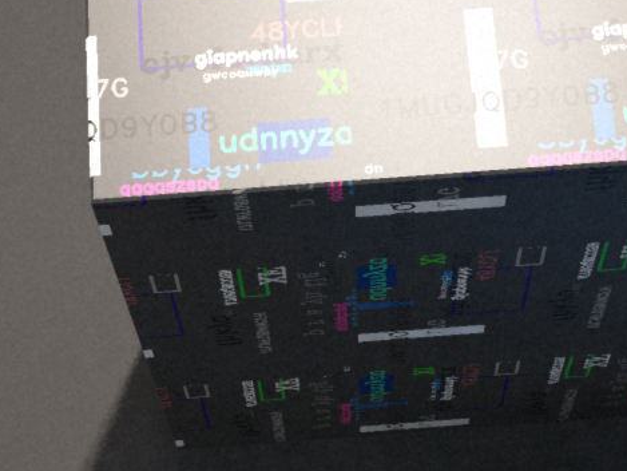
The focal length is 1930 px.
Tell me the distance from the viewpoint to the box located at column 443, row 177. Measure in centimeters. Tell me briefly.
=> Looks like 44.2cm.
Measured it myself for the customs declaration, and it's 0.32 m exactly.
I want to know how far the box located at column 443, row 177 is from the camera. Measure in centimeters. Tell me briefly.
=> Depth: 32cm.
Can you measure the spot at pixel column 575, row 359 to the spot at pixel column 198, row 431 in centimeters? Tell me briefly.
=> 9.1cm
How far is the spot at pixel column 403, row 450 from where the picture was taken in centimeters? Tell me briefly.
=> The camera is 46.2cm from the spot at pixel column 403, row 450.
